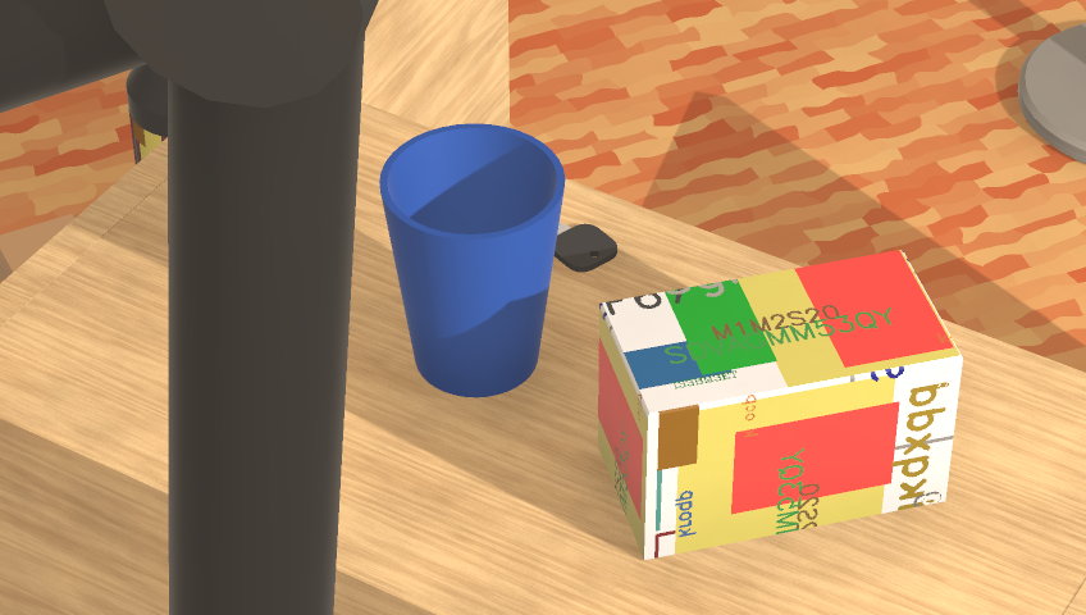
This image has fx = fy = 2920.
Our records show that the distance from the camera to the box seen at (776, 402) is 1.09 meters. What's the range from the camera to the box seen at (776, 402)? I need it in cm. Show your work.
Distance ≈ 109.0 cm (from the question)
Answer: 109.0 cm
